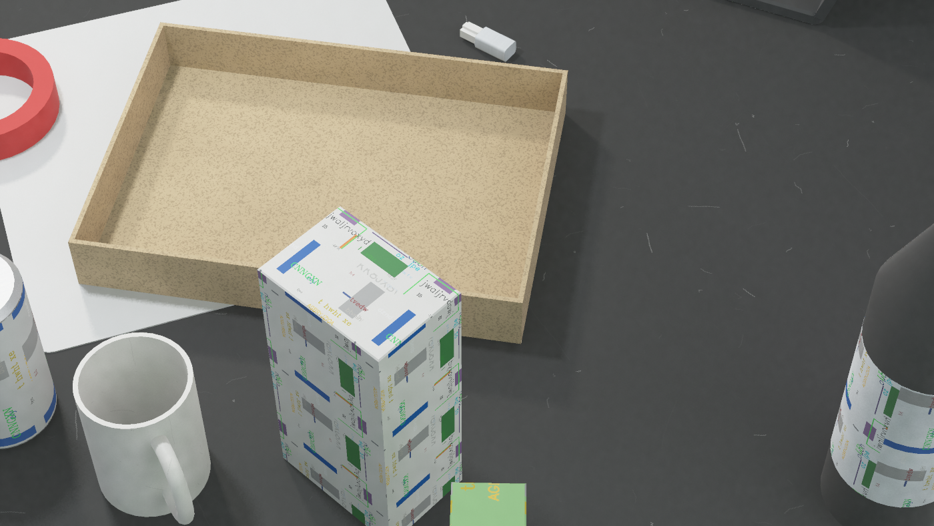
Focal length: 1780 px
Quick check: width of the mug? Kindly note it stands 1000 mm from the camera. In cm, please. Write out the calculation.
Distance ≈ 100.0 cm (your figure)
Opposite edges: (87, 442), (202, 420)
Size in pixels = √((202 - 87)² + (442 - 420)²) = 117 px
Physical size = distance × size in pixels / focal length = 100.0 × 117 / 1780 = 6.6 cm
